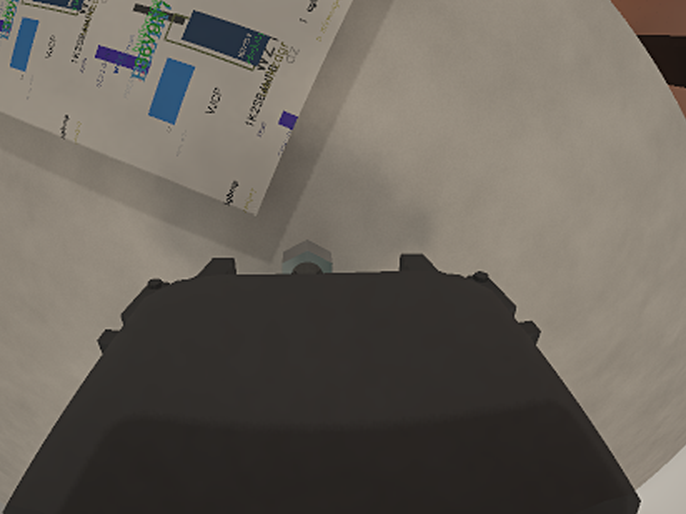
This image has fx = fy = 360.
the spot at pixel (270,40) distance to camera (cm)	9.2
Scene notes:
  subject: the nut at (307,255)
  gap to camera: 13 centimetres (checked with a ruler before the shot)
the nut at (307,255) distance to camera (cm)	13
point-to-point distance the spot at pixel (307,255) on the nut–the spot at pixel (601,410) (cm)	30.8
